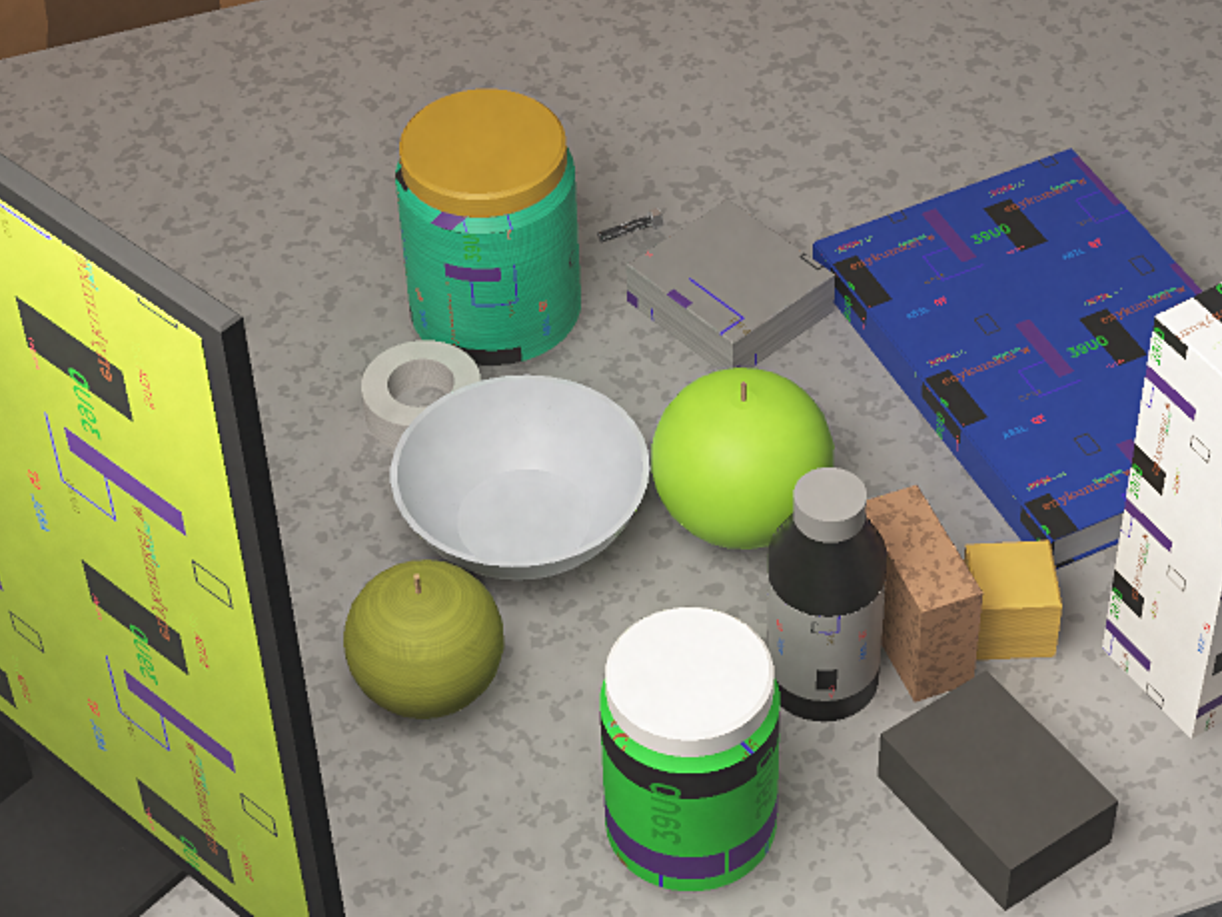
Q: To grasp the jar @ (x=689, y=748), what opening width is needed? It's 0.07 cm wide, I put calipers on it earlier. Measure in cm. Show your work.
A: 0.07 cm can't be right, so I'll go by the picture.
Distance ≈ 113.2 cm
Edges: (602, 749), (777, 749)
Size in the image = 777 - 602 = 175 px
Focal length ≈ 2850 px
Actual size = distance * size in the image / focal length = 113.2 * 175 / 2850 = 7.0 cm
